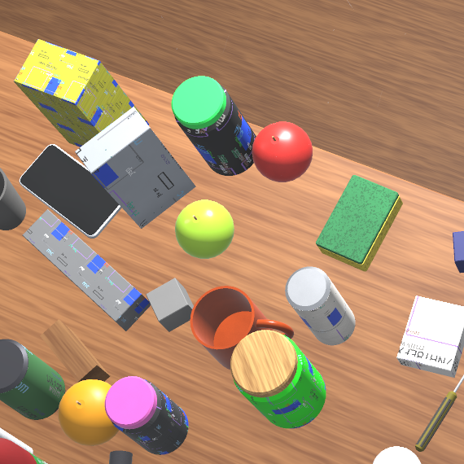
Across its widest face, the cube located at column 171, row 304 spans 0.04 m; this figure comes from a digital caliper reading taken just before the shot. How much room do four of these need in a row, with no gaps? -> 0.16 m.
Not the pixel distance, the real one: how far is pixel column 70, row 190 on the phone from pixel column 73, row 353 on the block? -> 0.21 m.
